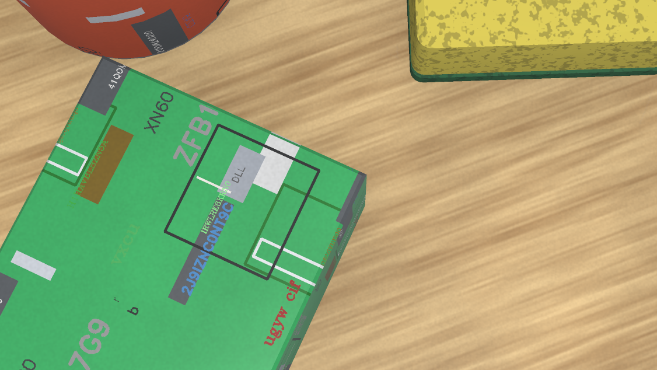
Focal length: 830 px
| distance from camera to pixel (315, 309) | 21.9 centimetres |
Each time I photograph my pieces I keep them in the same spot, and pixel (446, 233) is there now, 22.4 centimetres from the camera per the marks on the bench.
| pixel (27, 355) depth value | 17.7 centimetres |
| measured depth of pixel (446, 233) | 22.4 centimetres |
